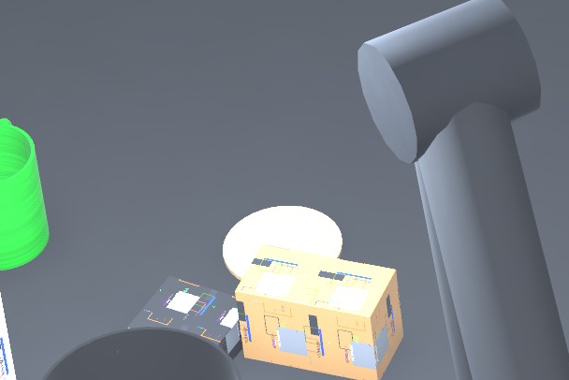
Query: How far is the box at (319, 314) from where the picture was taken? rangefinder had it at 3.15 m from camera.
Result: 3.15 m
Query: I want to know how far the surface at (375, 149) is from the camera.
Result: 3.34 m
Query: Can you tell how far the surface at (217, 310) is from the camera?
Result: 3.2 m
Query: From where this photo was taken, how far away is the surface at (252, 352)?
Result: 3.19 m
